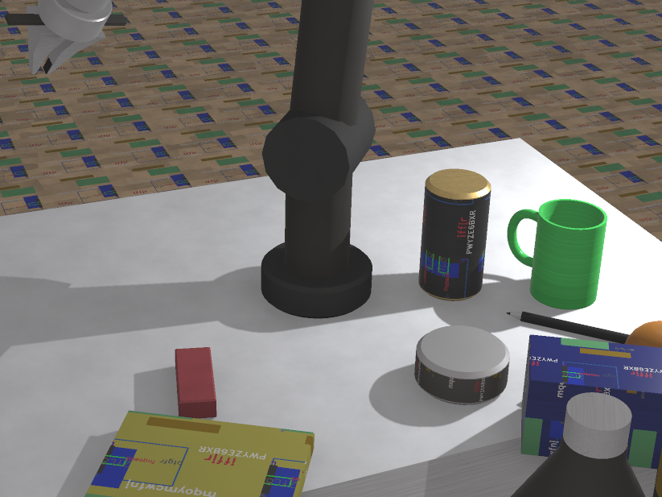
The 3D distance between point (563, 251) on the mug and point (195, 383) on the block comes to 0.392 metres.
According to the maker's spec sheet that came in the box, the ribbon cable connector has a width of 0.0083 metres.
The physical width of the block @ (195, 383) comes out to 0.032 metres.
